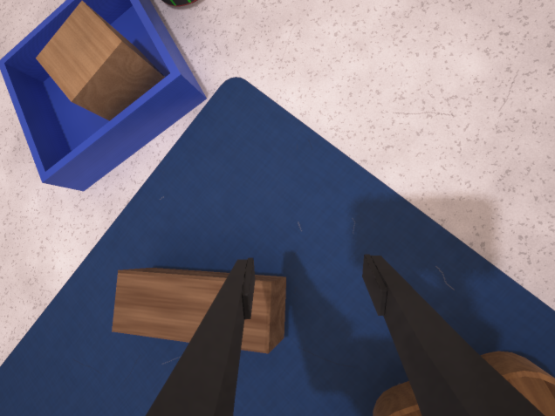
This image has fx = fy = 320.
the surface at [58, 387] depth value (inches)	8.6
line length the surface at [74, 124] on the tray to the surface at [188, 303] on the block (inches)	7
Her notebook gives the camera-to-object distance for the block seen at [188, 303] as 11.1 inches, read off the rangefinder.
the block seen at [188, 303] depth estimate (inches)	11.1
